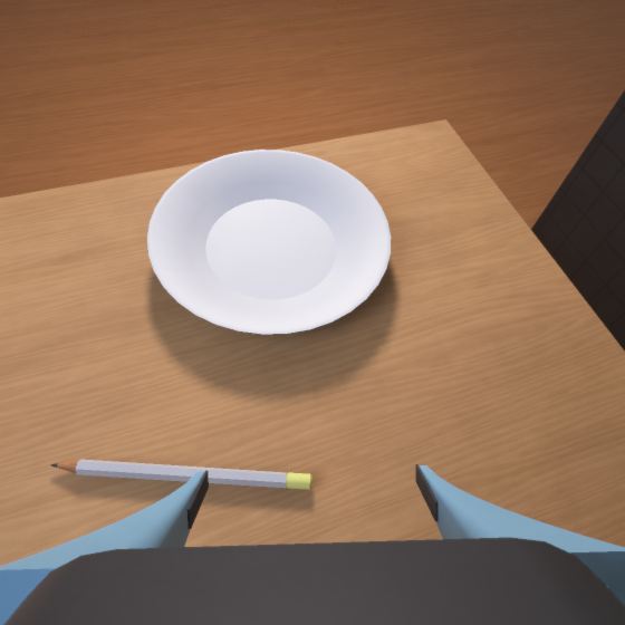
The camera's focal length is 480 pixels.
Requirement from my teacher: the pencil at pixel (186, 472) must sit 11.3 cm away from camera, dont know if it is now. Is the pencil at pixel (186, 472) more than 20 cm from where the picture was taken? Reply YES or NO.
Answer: YES.
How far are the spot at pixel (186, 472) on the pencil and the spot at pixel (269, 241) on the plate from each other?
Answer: 16.3 cm.
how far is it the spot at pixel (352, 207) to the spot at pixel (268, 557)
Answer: 29.9 cm.
